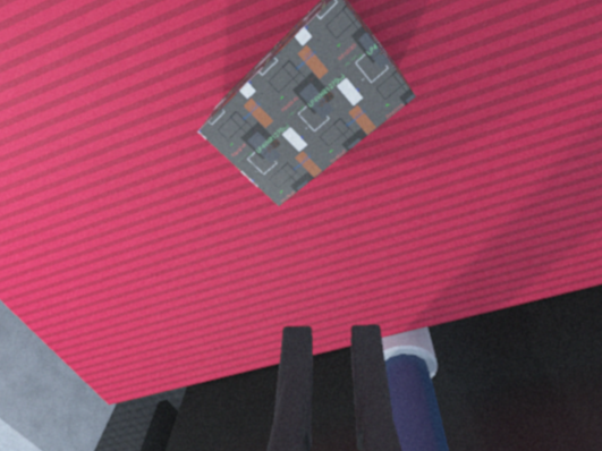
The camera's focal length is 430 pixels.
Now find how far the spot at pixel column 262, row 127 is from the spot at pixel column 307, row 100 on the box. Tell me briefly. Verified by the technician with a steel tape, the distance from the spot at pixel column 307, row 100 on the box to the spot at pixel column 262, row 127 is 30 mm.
From what you told me, 30 mm.
